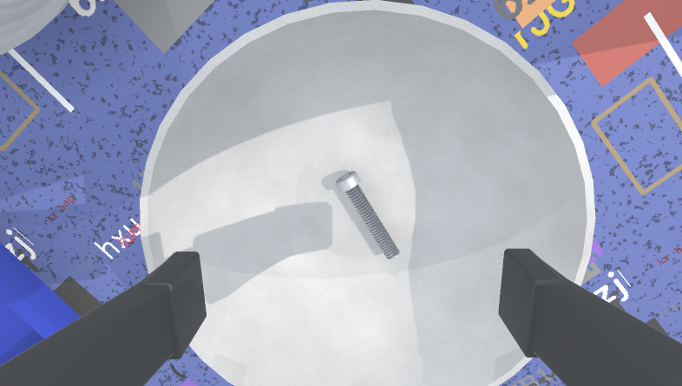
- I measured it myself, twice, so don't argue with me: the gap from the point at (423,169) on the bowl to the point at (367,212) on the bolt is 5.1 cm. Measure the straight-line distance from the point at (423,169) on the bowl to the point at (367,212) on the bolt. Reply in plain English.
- Straight line: 5.1 cm.
